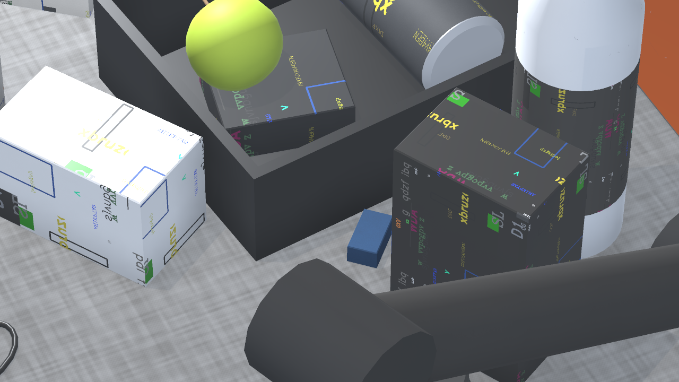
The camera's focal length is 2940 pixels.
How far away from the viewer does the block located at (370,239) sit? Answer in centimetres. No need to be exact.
186 centimetres.
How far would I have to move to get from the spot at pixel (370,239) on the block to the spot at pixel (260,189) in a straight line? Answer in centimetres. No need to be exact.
8 centimetres.
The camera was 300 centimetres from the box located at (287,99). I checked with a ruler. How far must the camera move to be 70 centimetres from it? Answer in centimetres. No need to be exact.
230 centimetres.
